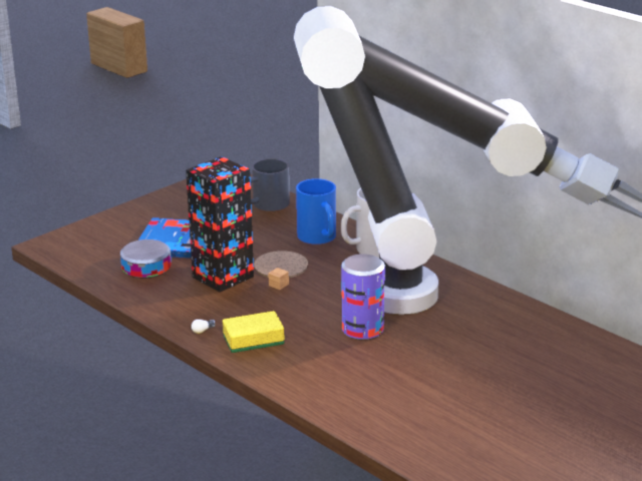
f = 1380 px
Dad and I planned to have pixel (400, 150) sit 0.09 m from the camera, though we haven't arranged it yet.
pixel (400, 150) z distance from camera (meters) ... 2.77
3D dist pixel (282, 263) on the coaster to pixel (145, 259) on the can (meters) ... 0.23
